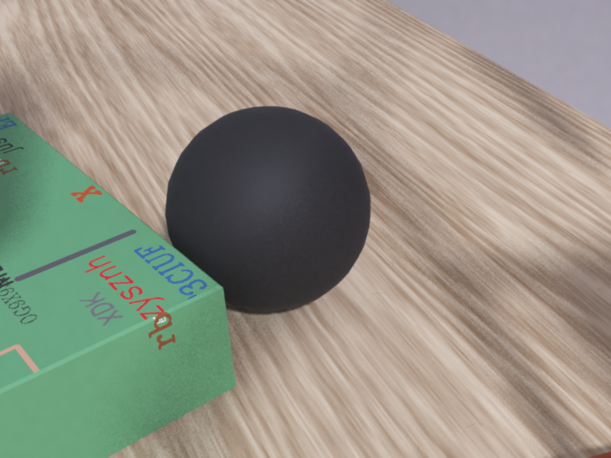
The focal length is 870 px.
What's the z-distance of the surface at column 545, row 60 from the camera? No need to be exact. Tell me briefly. Estimated at 2.77 meters.
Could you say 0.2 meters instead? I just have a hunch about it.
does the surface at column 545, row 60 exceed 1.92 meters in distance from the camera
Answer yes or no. Yes.
